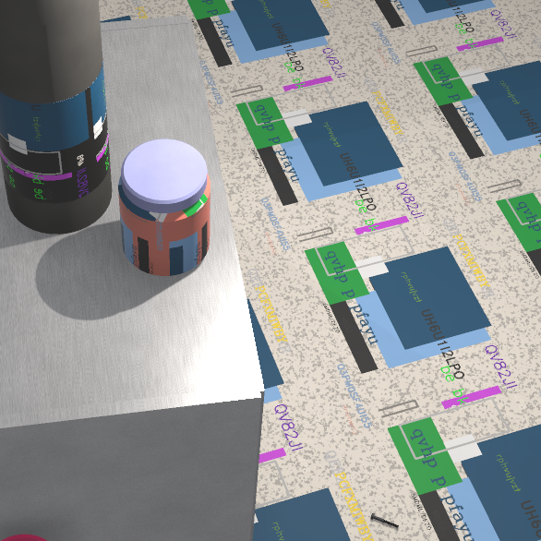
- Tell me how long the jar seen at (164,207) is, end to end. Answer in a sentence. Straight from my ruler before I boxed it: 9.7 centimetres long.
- You said it's 9.7 centimetres.
